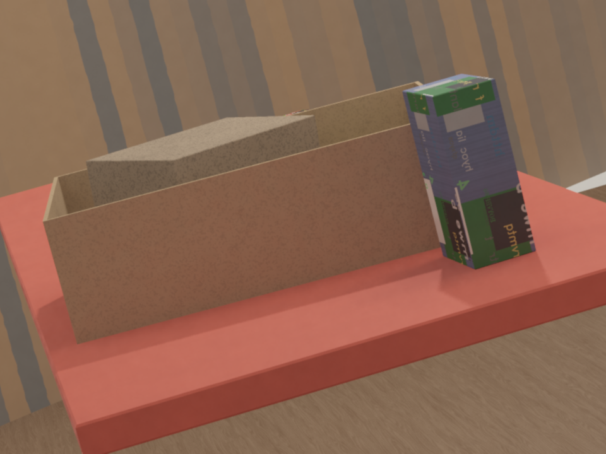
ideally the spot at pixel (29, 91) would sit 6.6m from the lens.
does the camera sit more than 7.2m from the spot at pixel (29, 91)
no
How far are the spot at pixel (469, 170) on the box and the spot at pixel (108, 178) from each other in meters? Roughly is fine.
approximately 0.4m
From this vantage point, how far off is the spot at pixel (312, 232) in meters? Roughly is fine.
approximately 2m
